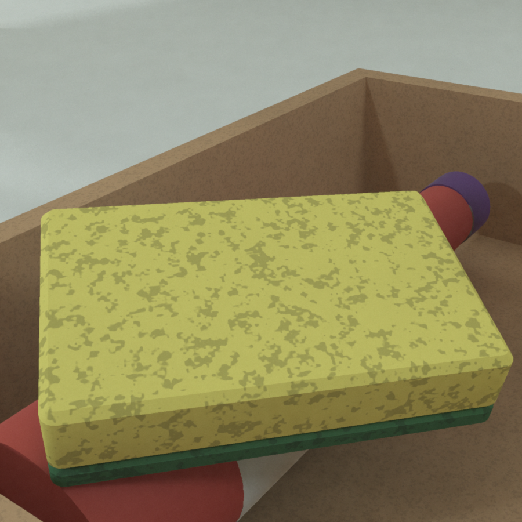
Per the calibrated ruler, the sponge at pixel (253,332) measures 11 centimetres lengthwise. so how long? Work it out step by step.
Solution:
True span: about 11.0 cm (given)
There's nothing to calculate: the length is 11.0 cm.
